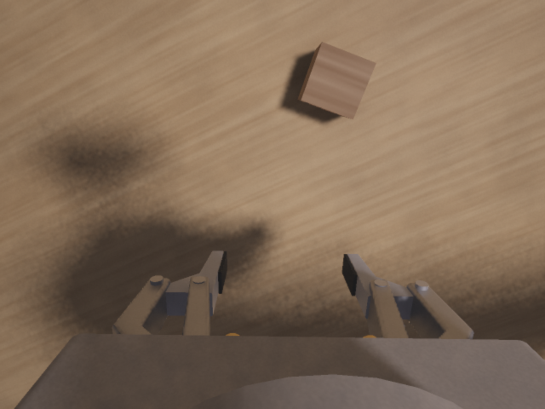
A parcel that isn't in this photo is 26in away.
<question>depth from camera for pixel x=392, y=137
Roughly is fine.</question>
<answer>10in.</answer>
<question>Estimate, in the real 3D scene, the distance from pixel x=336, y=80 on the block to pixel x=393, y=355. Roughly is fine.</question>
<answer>7in.</answer>
